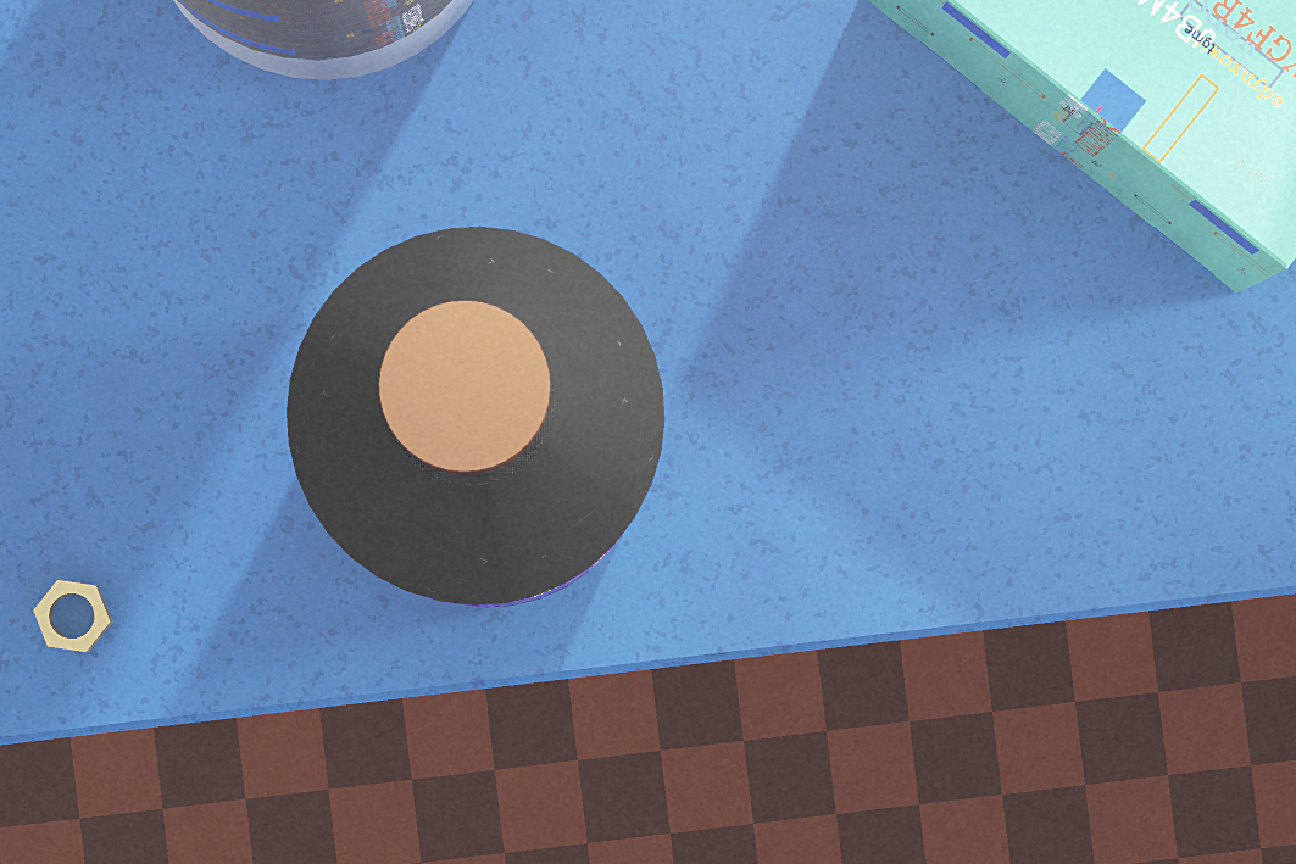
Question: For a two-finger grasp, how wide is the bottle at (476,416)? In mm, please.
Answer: 75 millimeters

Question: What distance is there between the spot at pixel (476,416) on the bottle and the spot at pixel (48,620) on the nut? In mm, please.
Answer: 314 millimeters

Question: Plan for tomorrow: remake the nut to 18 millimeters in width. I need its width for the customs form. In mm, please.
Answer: 19 millimeters

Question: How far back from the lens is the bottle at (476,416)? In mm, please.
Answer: 811 millimeters

